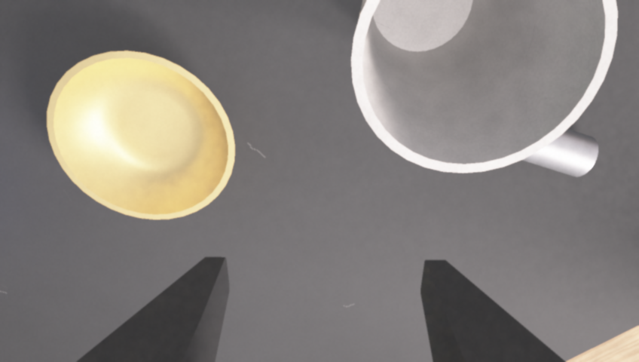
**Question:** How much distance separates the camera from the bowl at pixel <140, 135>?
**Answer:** 9.5 inches, roughly.

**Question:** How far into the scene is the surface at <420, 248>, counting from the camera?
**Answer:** Depth: 11.1 inches.

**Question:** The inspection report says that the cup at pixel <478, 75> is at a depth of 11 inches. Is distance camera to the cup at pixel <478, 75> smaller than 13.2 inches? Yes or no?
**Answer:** yes

